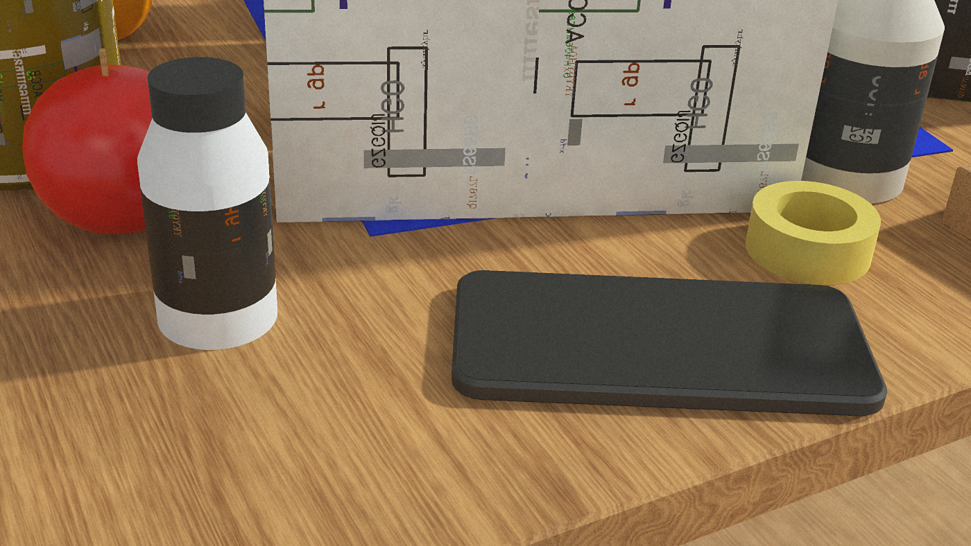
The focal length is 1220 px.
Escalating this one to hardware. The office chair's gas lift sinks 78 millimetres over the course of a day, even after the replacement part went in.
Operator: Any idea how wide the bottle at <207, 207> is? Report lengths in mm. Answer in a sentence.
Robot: I'd say 42 mm.
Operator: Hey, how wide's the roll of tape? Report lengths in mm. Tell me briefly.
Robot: Just about 49 mm.
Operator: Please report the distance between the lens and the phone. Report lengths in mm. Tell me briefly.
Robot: 424 mm, roughly.
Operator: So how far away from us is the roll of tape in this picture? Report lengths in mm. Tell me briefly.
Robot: 467 mm, roughly.
